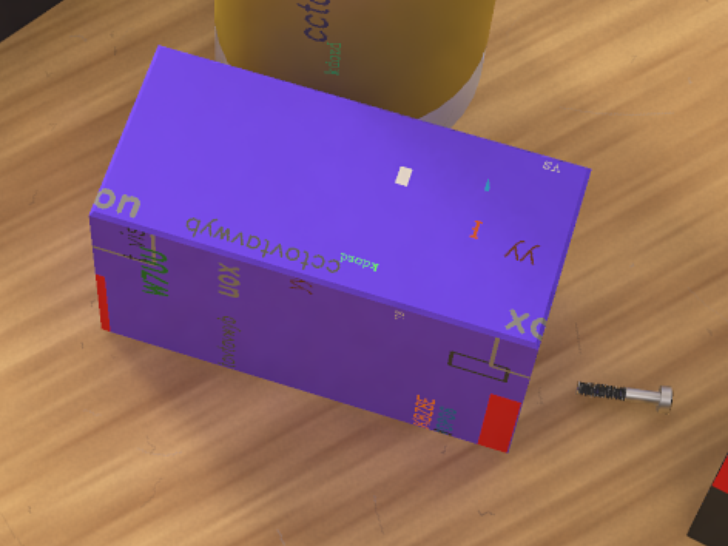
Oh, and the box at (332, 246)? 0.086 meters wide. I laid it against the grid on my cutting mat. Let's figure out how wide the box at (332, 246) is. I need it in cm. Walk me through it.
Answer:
Physical size ≈ 8.6 cm (as stated)
So the width is 8.6 cm.
